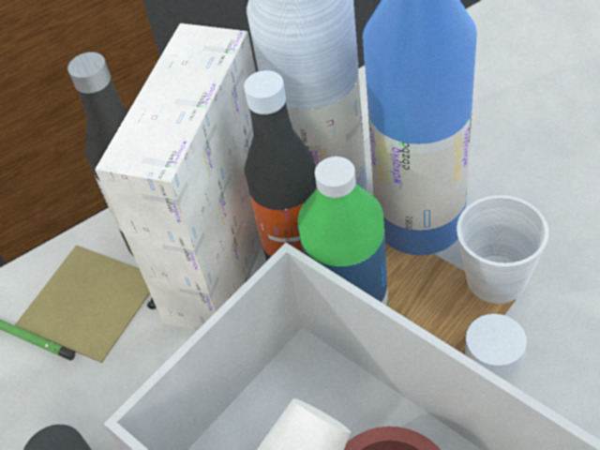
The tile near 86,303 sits 83.2 centimetres from the camera.
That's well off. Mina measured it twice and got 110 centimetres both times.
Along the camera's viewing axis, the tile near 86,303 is 110 centimetres out.
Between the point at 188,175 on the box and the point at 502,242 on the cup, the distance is 41.3 centimetres.
